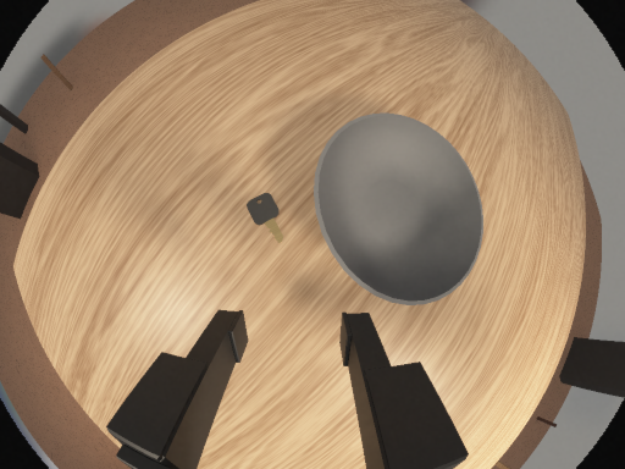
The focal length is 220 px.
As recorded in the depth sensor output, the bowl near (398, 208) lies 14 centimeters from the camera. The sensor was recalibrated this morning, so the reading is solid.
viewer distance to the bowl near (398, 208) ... 14 centimeters.
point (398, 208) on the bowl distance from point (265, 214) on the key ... 9 centimeters.
